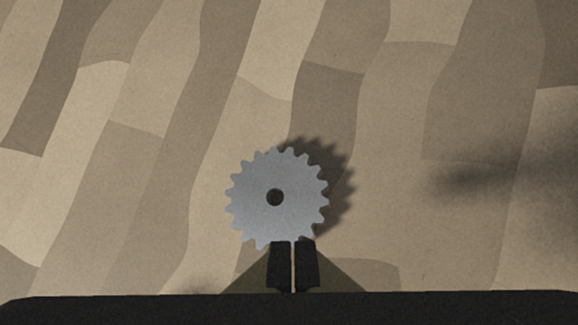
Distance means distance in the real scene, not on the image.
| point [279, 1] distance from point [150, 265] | 16 cm |
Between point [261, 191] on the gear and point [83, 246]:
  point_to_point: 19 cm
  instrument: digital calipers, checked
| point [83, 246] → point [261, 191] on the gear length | 19 cm |
